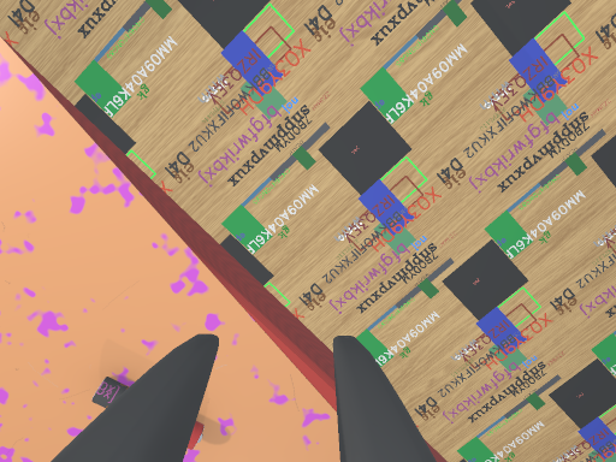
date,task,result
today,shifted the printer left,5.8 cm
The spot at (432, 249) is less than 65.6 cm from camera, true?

No.

